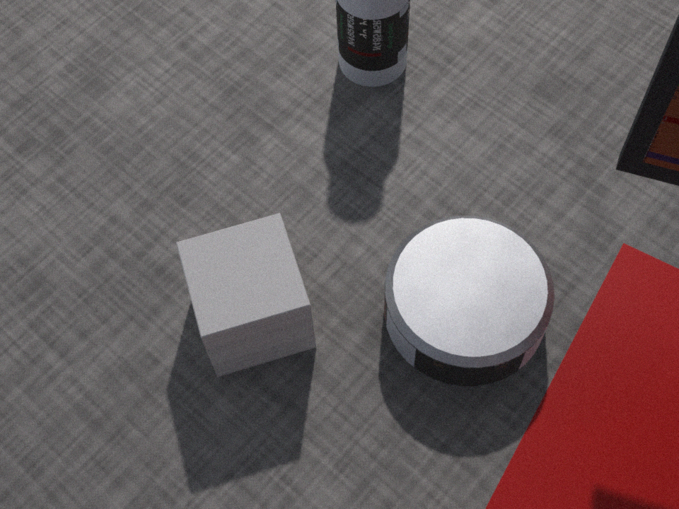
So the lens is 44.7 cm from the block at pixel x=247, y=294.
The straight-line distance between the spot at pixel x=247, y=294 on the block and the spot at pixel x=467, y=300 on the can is 10.9 cm.
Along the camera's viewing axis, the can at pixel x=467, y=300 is 46.3 cm out.
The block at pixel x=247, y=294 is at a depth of 44.7 cm.
